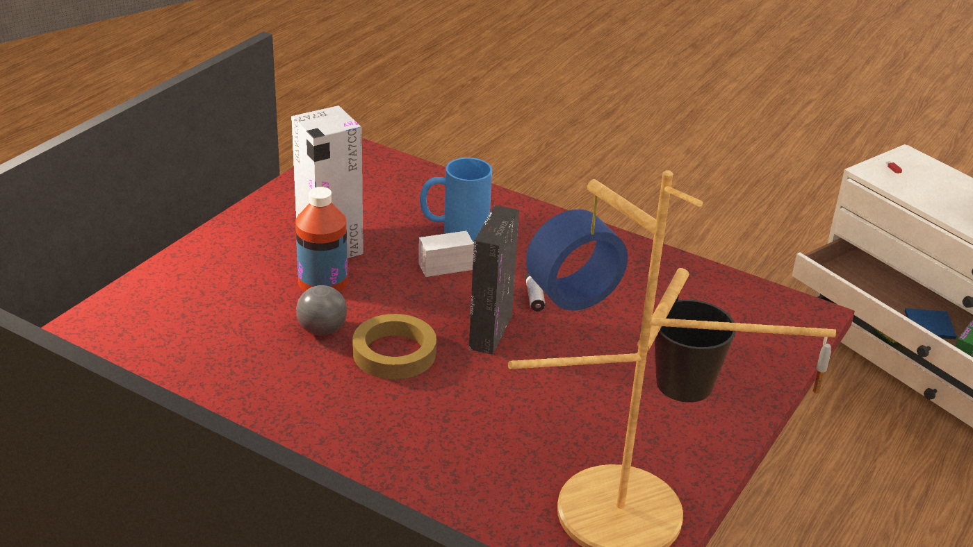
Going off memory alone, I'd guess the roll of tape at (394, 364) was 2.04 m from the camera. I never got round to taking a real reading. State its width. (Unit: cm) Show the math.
Distance from the camera ≈ 166.0 cm
Edges: (353, 346), (436, 346)
Apparent size = 436 − 353 = 83 px
Focal length ≈ 1300 px
True size = distance from the camera × apparent size ÷ focal length = 166.0 × 83 ÷ 1300 = 10.6 cm
